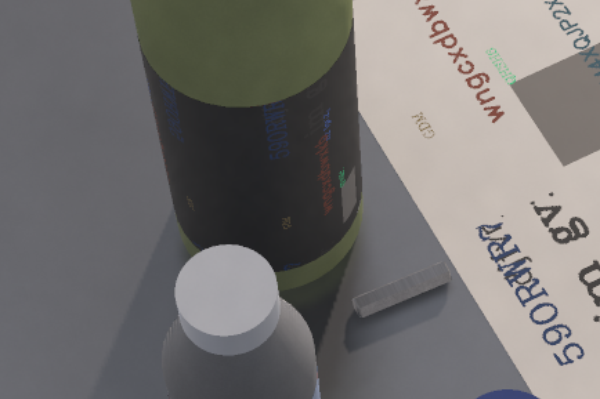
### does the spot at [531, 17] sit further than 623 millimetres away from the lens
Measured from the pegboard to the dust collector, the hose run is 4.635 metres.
yes

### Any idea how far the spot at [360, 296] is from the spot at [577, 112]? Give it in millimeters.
around 115 millimetres

